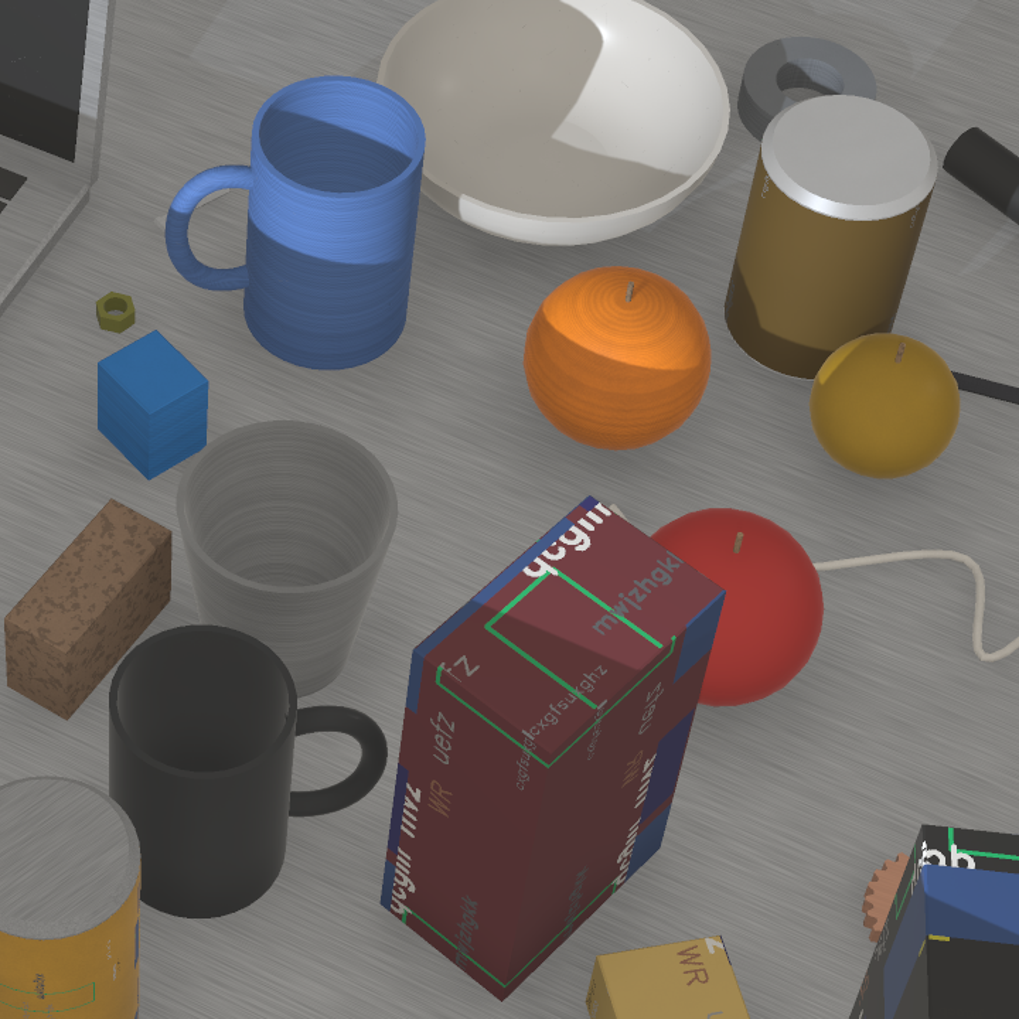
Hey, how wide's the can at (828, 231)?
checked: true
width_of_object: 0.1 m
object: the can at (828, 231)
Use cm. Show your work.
Actual size ≈ 10.0 cm (from the question)
Answer: 10.0 cm
